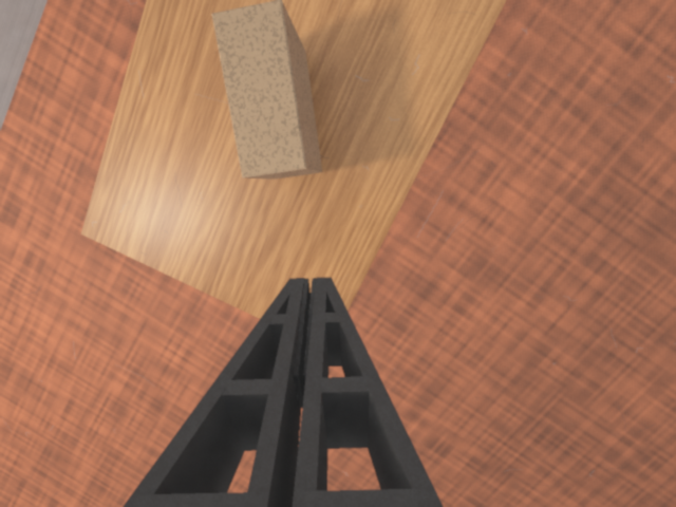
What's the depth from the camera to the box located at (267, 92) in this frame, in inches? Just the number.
6.3
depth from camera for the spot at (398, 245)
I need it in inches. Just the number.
9.2
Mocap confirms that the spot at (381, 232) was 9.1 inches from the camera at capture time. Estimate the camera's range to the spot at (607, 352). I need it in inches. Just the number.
9.3
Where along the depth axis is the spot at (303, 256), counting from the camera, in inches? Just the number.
9.4
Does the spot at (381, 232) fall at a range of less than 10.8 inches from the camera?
Yes
